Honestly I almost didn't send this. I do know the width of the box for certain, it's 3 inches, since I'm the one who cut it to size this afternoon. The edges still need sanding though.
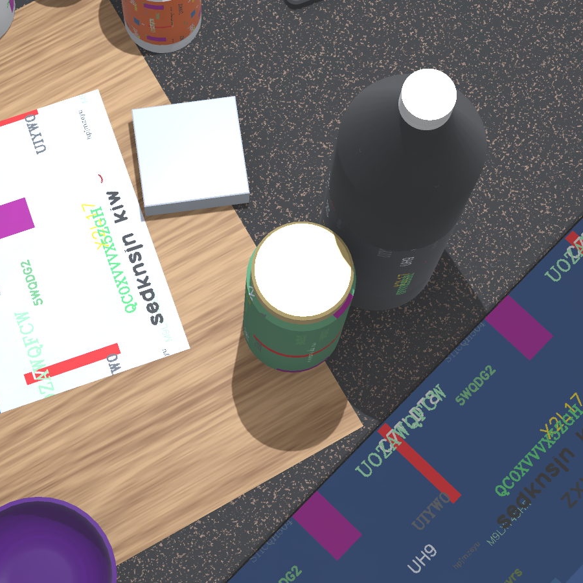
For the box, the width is 3 inches.
